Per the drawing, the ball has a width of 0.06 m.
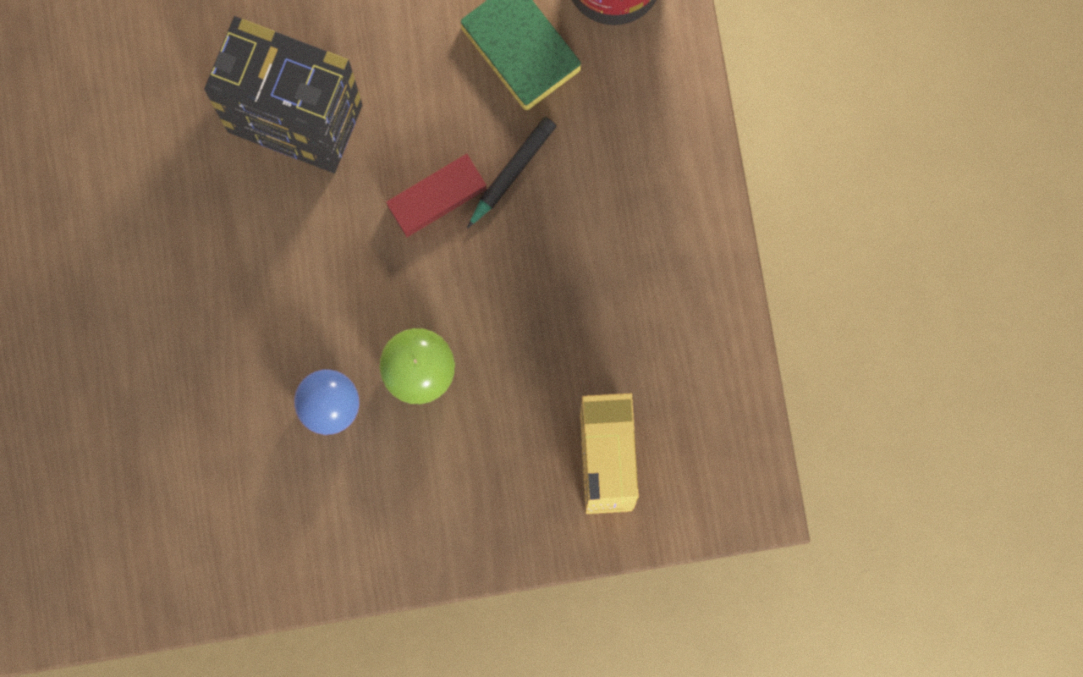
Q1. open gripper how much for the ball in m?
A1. 0.06 m

